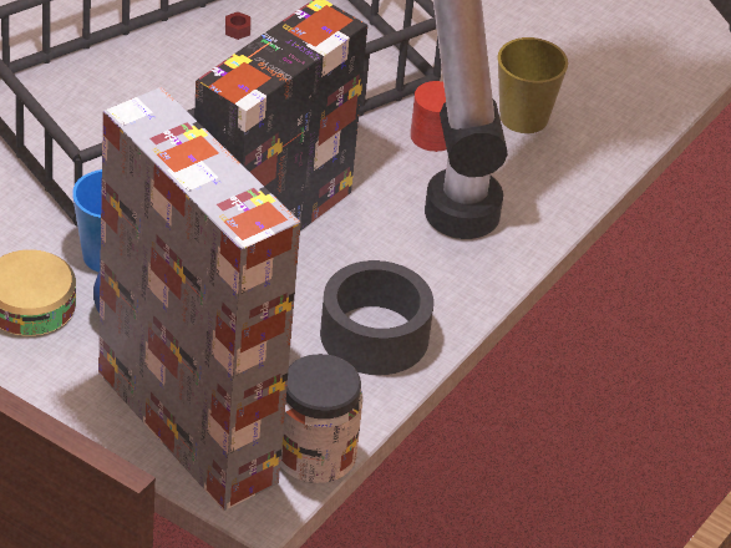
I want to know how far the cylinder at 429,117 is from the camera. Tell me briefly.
Roughly 2.75 meters from the viewpoint.
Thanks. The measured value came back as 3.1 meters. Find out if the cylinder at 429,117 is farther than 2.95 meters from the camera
Yes
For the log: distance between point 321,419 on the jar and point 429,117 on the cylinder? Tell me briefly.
I get 0.52 meters.
